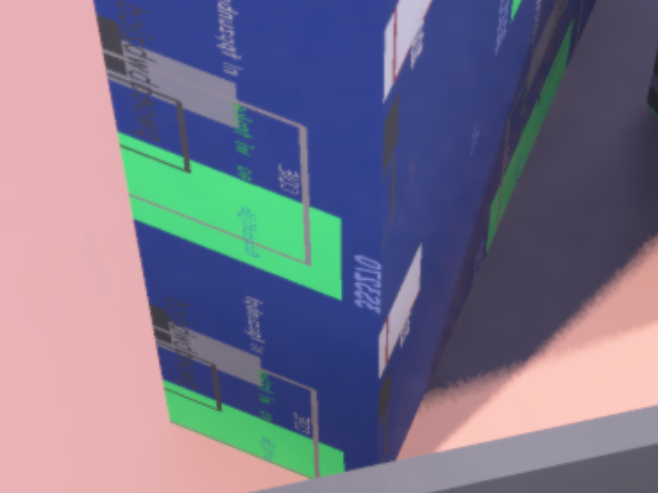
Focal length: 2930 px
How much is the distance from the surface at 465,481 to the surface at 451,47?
around 101 mm
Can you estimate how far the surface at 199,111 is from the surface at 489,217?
around 197 mm
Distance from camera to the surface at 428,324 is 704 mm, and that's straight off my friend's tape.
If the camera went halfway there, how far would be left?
352 mm
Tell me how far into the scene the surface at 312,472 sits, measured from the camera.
around 739 mm
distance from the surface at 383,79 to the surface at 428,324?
around 200 mm
